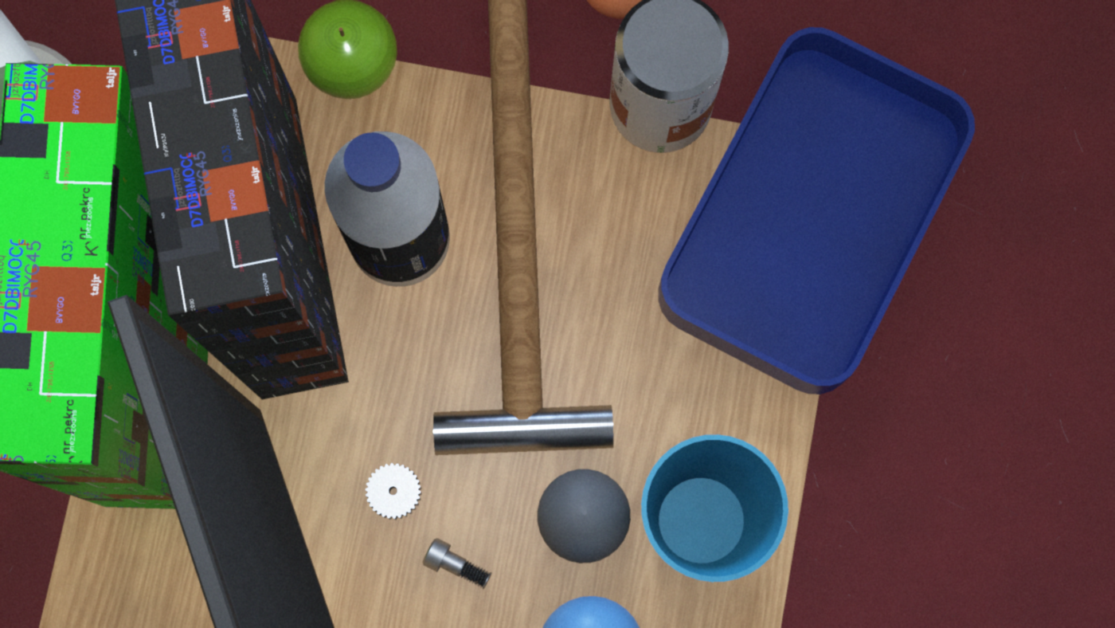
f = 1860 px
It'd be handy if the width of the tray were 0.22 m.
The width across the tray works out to 0.134 m.
